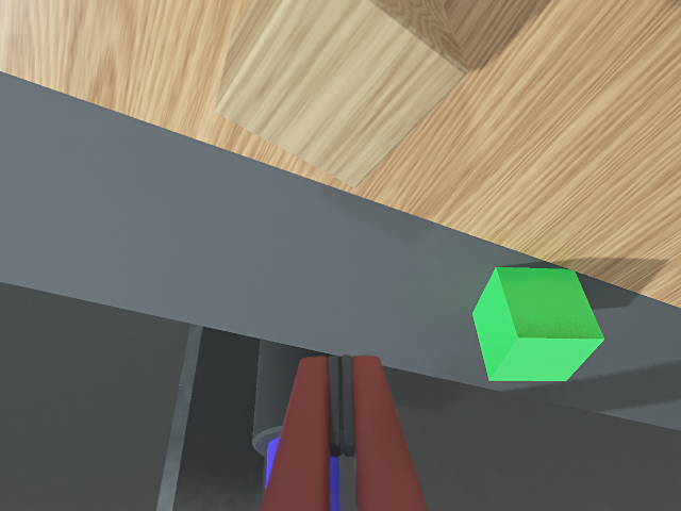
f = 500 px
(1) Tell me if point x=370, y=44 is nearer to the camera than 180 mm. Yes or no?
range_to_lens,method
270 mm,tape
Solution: no
